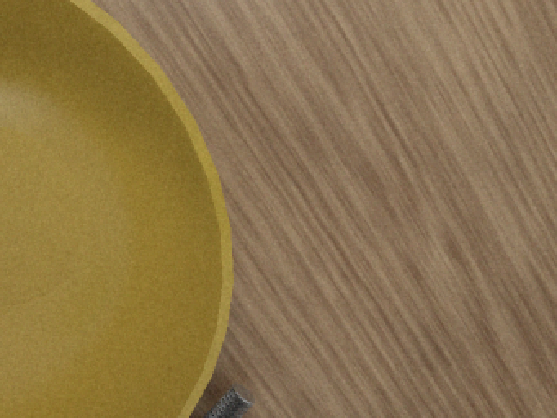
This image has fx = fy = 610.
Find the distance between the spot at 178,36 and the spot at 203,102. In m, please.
0.024 metres
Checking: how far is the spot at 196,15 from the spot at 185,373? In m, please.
0.124 metres
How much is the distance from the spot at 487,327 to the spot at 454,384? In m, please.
0.028 metres
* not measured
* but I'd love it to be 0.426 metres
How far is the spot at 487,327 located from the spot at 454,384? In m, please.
0.028 metres
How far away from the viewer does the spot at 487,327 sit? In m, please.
0.259 metres
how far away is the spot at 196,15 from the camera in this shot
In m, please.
0.22 metres
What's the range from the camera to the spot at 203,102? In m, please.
0.227 metres
